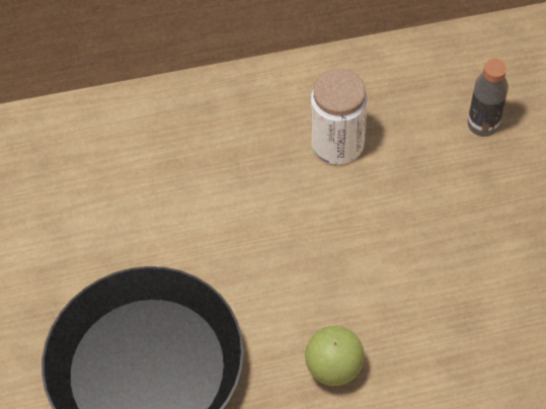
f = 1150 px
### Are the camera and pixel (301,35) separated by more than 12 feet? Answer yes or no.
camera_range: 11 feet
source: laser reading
no

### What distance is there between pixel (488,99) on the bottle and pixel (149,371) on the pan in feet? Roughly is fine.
2 feet

